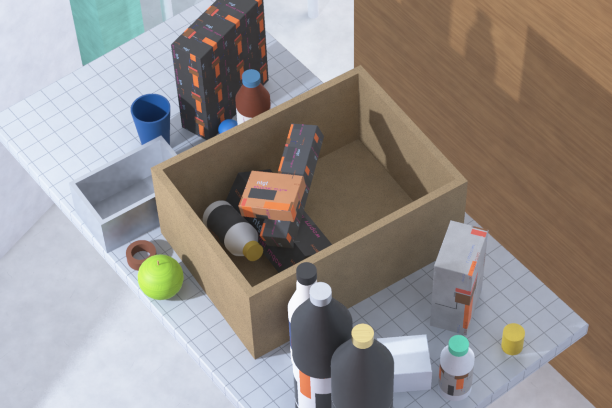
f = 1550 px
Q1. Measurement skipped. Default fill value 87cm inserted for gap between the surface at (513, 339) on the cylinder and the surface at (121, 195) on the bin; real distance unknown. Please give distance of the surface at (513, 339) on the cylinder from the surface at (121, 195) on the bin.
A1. 71cm

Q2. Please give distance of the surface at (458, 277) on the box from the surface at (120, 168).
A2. 63cm

